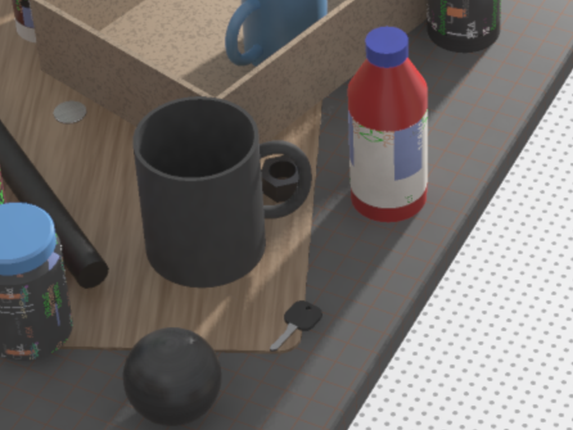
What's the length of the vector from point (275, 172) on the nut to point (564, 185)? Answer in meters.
1.35 m

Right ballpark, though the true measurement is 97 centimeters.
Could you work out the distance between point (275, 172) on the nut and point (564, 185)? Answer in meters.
0.97 m

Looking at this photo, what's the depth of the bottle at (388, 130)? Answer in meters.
1.11 m

